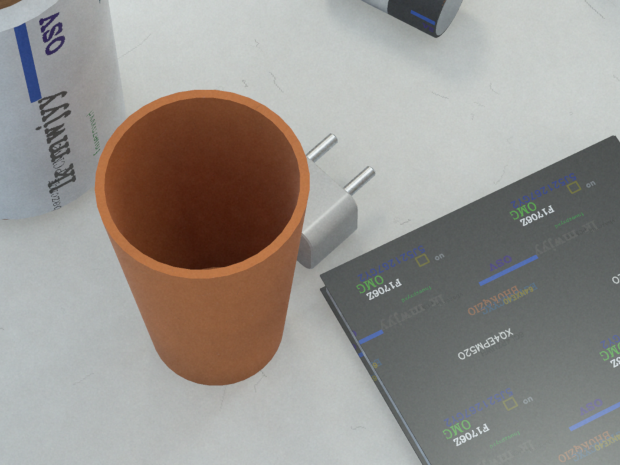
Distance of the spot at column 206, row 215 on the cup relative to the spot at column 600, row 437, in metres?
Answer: 0.154 m
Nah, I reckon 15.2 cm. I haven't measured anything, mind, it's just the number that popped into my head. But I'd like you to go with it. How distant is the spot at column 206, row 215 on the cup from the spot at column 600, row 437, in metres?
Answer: 0.154 m
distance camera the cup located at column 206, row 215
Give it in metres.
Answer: 0.799 m
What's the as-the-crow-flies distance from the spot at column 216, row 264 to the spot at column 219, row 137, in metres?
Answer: 0.078 m
